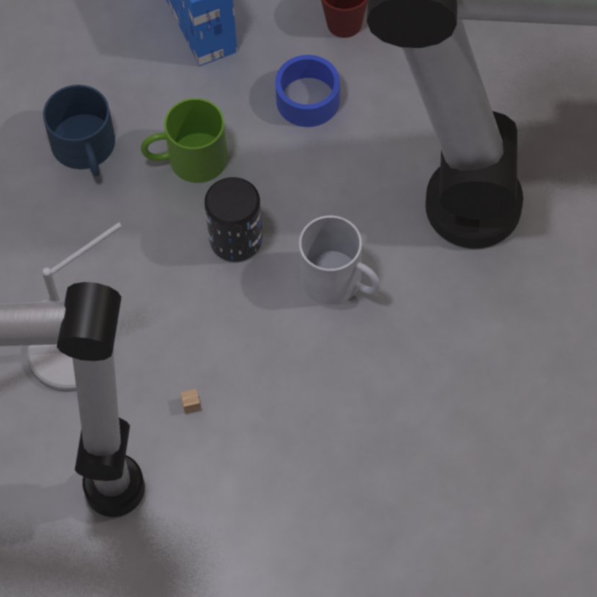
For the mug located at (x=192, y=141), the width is 0.1 m.
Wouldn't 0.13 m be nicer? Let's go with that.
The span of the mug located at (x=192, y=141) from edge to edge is 0.1 m.
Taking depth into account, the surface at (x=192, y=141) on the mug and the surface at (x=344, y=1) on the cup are 0.31 m apart.
